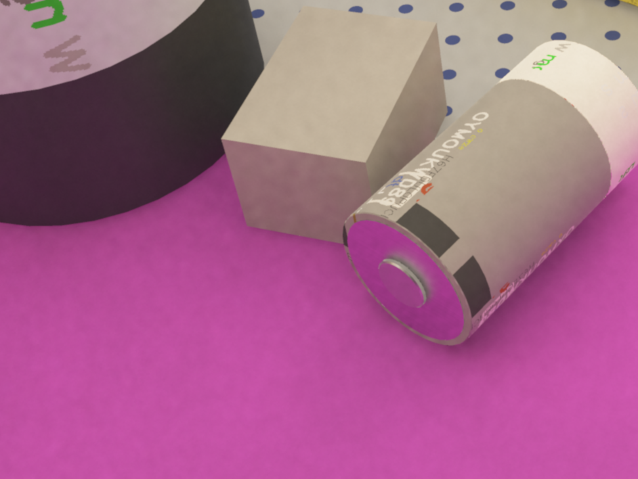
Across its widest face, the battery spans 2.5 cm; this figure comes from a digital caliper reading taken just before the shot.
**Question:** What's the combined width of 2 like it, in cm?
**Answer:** 5 cm.

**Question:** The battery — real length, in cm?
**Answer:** 5.4 cm.

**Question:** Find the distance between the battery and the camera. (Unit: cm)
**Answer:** 19.6 cm.

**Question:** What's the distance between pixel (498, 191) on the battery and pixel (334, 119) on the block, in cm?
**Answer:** 3.4 cm.

